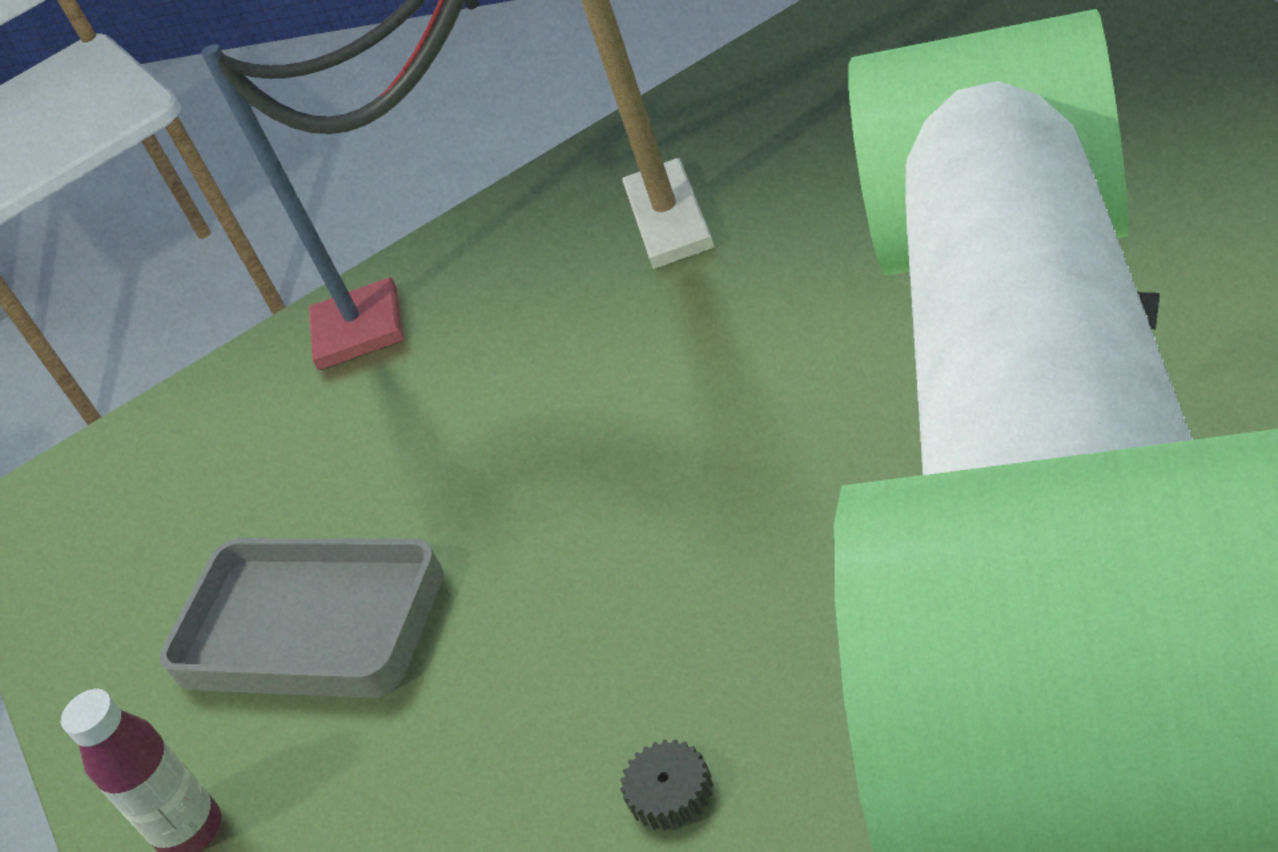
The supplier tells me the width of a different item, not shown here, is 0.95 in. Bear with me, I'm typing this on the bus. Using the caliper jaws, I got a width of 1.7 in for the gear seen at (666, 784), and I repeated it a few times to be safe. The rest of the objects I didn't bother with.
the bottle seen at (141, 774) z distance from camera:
32.3 in.
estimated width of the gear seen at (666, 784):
1.7 in.
